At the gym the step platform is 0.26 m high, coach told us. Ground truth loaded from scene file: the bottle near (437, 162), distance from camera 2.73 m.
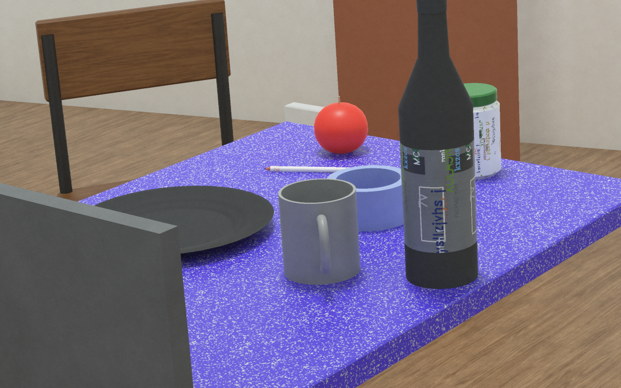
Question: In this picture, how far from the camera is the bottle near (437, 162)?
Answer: 2.73 m

